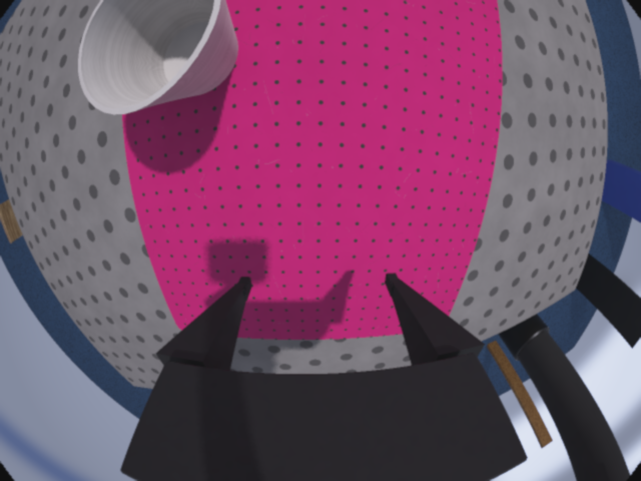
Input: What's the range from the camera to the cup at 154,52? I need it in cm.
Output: 10.7
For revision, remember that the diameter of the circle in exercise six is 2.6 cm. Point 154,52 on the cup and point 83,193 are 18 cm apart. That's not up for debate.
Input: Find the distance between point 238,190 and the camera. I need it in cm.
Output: 19.3
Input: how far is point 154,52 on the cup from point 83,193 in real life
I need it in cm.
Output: 18
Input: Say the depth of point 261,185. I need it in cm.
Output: 19.3
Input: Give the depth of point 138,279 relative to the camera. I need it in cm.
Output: 23.2
